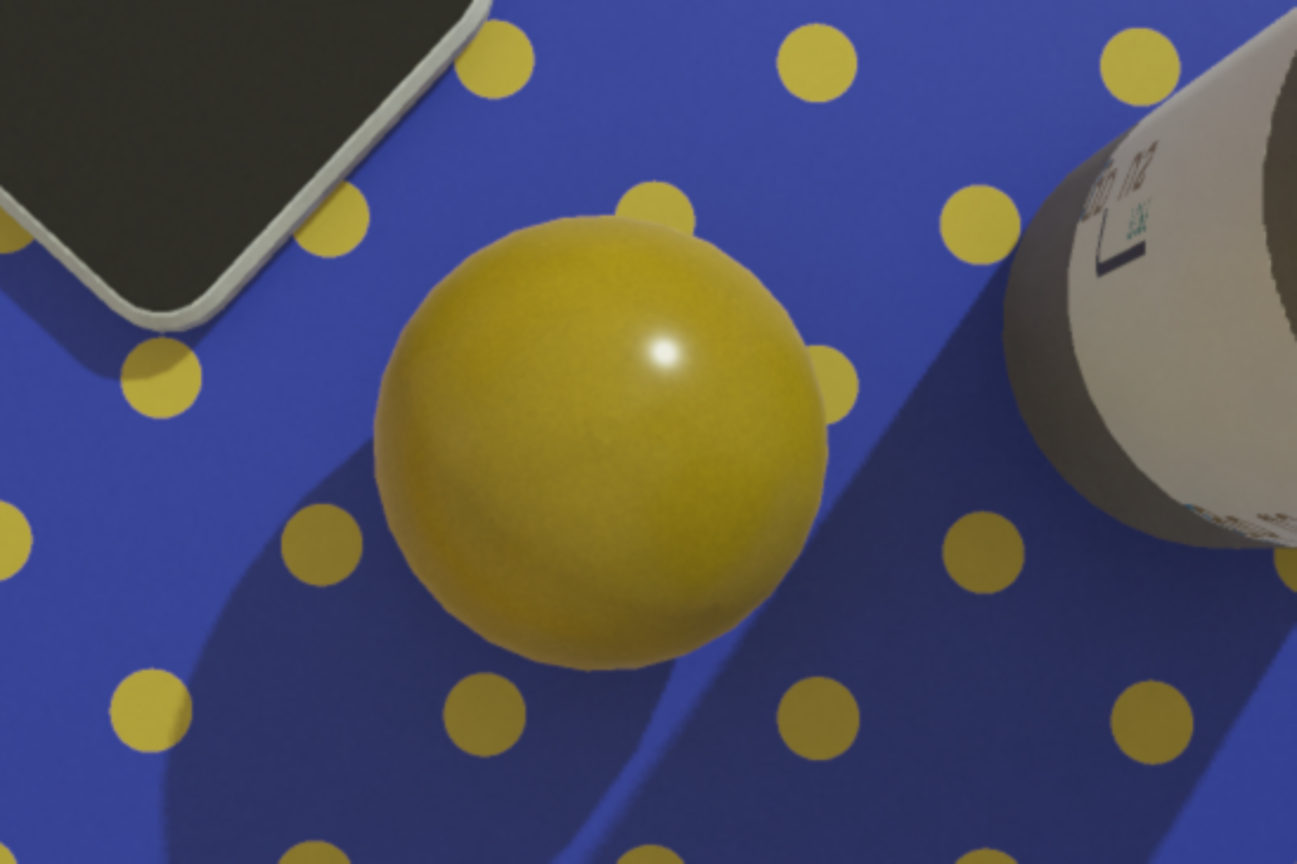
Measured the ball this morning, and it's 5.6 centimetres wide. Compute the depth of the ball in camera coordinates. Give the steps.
Real span ~ 5.6 cm (as stated)
Edge pixels: (375, 442), (827, 442)
Apparent span = 827 - 375 = 452 px
Focal length ~ 2290 px
Distance = focal length * real span / apparent span = 2290 * 5.6 / 452 = 28.4 cm
